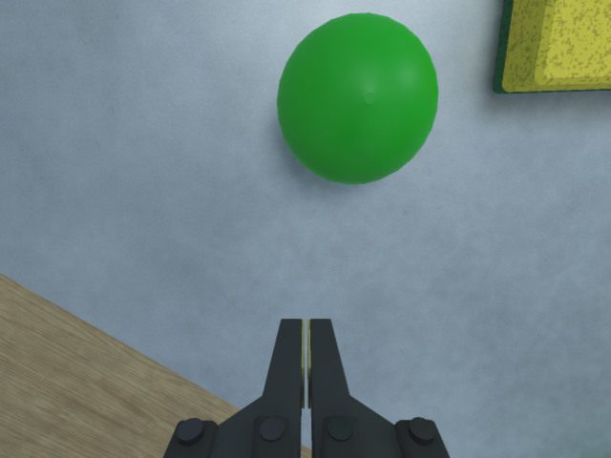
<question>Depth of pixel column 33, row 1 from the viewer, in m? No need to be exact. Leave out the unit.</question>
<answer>0.13</answer>
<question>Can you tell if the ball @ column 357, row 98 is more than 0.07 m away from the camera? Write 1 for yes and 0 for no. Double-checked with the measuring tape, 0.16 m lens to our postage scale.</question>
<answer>1</answer>
